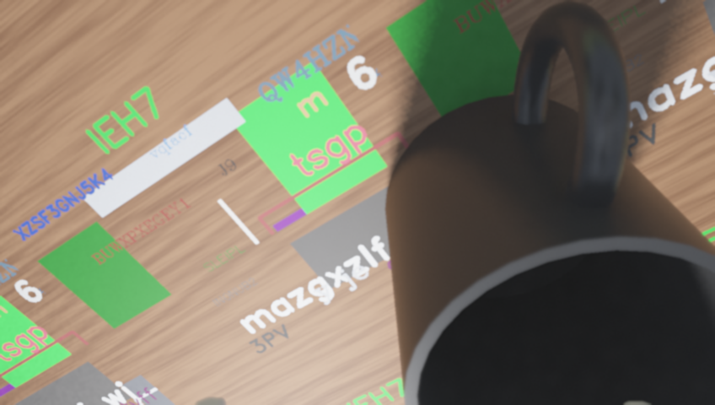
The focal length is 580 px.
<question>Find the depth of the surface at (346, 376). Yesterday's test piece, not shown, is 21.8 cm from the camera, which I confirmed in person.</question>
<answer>24.7 cm</answer>
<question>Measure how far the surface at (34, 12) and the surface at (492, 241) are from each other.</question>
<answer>15.1 cm</answer>
